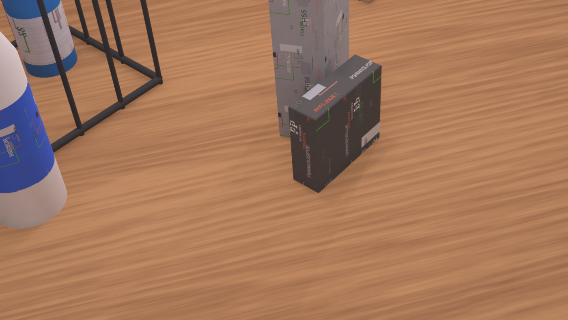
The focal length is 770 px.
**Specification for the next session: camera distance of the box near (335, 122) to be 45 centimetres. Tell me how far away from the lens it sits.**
59.2 centimetres

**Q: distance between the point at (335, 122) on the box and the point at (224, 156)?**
11.5 centimetres

